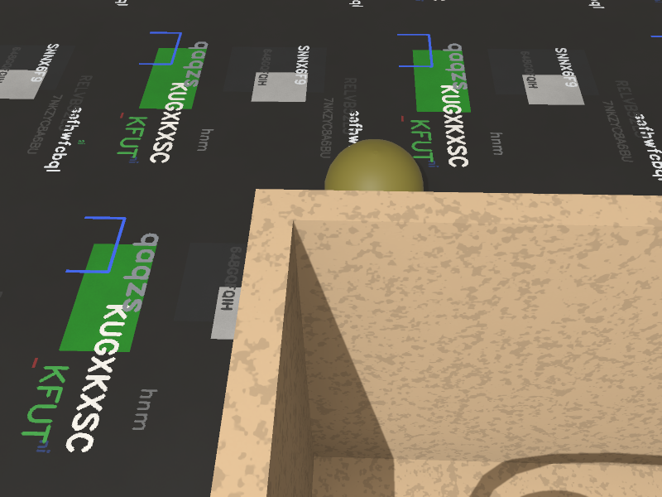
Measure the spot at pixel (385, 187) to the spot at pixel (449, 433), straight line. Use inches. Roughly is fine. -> roughly 5 inches
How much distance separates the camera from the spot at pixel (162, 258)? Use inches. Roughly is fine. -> 16 inches or so.
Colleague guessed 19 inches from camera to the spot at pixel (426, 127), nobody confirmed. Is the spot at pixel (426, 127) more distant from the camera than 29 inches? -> no
